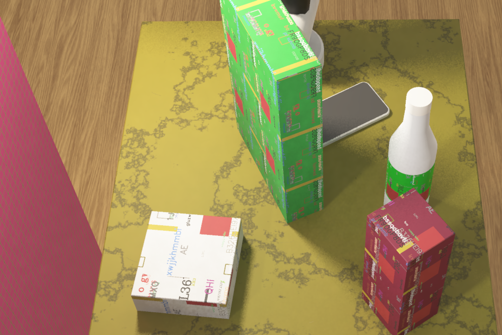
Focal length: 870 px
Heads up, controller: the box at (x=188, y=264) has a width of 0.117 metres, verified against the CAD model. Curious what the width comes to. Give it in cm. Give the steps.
True span = 11.7 cm (from the question)
Answer: 11.7 cm
